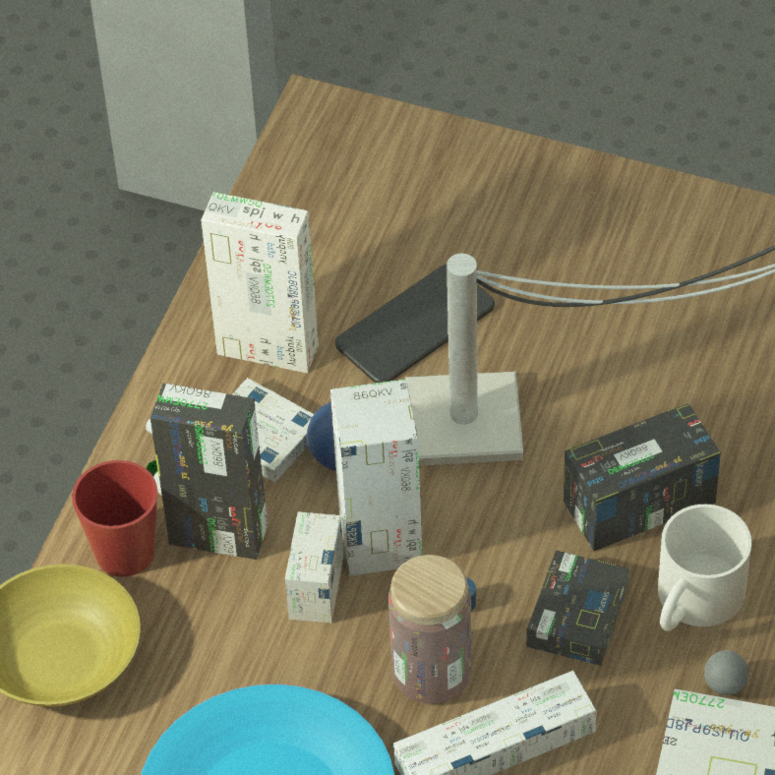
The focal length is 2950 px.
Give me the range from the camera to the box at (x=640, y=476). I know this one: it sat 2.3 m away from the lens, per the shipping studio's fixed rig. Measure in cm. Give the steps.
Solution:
Distance from the camera = 230.0 cm (given)
Answer: 230.0 cm
